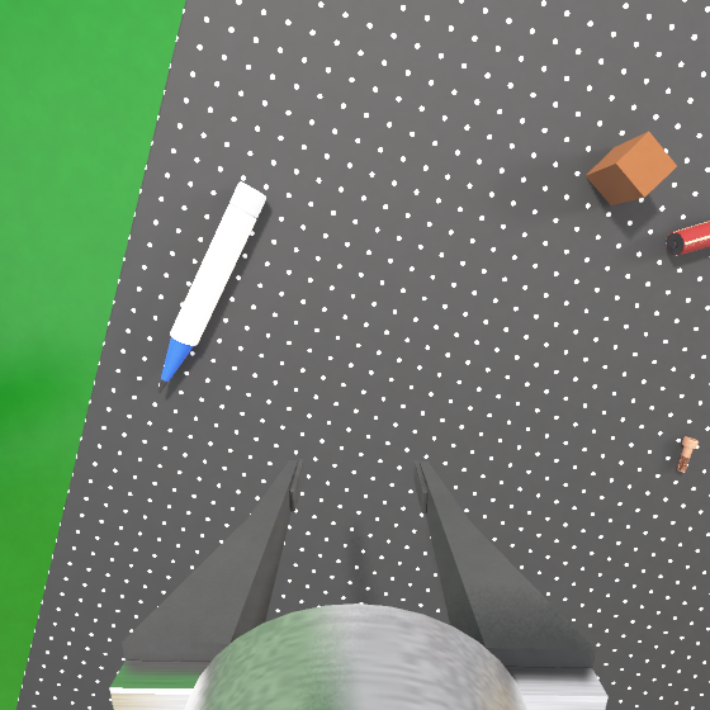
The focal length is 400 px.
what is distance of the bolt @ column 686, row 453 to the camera Close to 26.5 cm.
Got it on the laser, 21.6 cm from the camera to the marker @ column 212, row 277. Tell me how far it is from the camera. It's 21.6 cm away.
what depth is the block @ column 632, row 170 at That's 19.4 cm.
